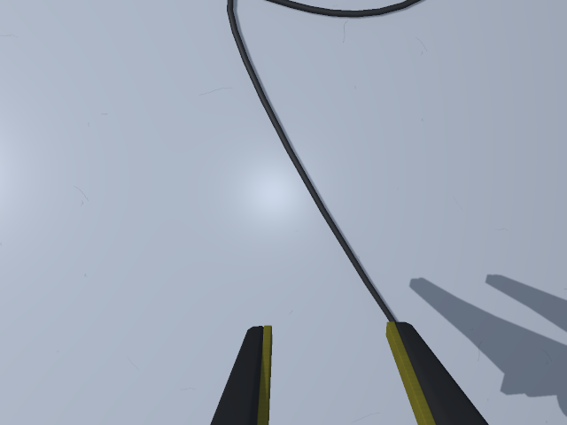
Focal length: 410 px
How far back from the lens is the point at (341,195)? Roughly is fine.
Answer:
0.22 metres
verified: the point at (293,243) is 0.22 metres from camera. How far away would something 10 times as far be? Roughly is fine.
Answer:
2.2 metres
